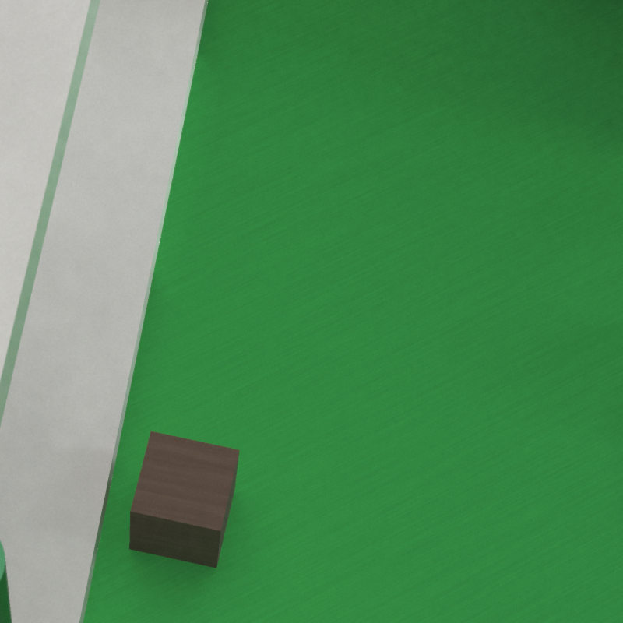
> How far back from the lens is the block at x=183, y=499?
About 63.6cm
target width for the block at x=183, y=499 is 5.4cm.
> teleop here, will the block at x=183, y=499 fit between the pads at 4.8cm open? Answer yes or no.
Yes
